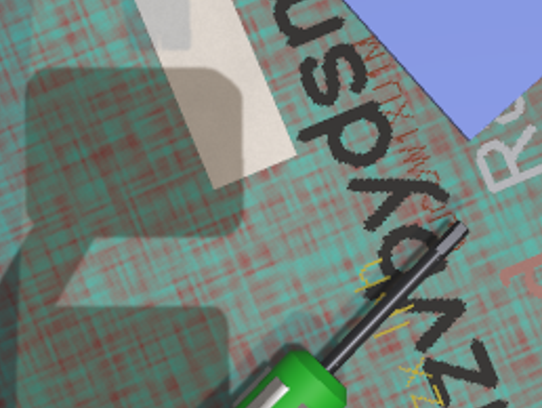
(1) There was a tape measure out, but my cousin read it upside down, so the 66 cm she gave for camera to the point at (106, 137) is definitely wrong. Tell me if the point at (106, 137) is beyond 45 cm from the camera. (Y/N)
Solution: N
